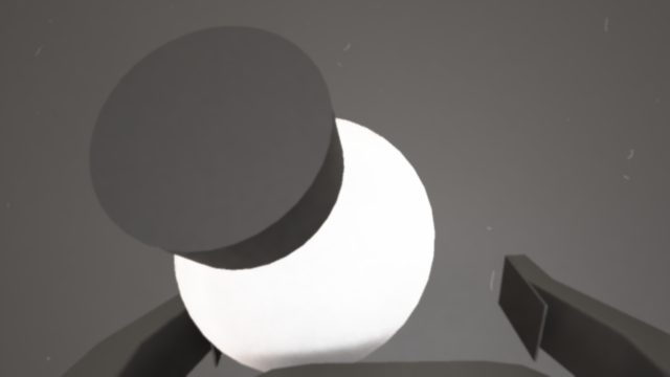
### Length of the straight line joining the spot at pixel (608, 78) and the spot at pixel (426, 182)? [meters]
Somewhere around 0.121 m.

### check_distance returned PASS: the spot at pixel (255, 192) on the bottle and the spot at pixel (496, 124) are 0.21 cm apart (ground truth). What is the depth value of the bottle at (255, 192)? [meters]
Roughly 0.043 m from the viewpoint.

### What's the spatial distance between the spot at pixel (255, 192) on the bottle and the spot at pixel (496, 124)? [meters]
0.21 cm can't be right. It looks like about 0.21 m.

